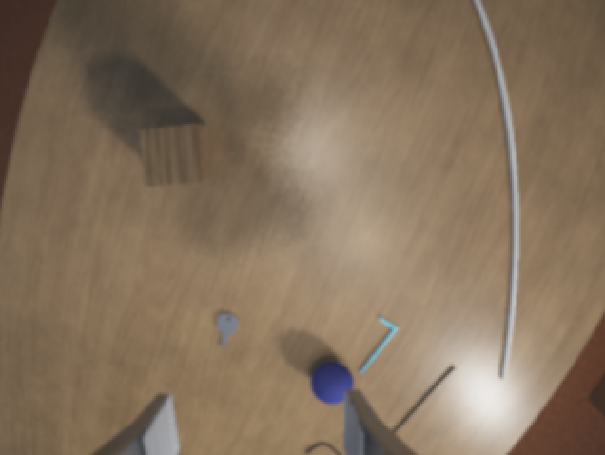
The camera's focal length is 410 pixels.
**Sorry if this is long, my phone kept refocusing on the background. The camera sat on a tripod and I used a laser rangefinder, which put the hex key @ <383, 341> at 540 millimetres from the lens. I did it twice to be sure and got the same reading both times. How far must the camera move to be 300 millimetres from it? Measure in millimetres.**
240 millimetres

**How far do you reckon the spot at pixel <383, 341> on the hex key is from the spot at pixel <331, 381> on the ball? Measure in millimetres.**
96 millimetres

